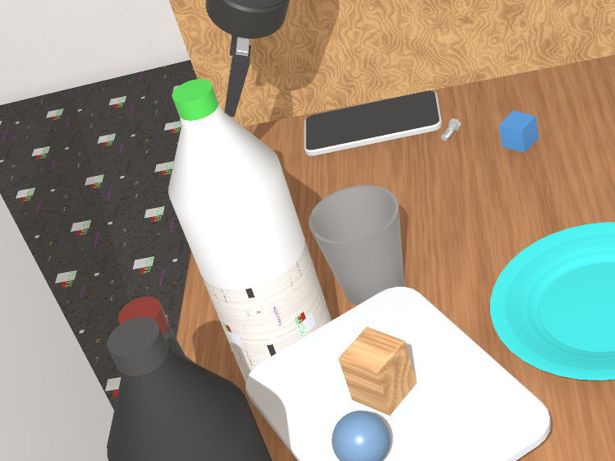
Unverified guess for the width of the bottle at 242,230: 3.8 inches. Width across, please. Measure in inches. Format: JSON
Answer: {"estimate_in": 3.4}
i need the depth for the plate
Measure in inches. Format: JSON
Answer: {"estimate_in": 39.7}
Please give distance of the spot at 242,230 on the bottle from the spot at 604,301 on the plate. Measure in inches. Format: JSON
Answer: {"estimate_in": 13.5}
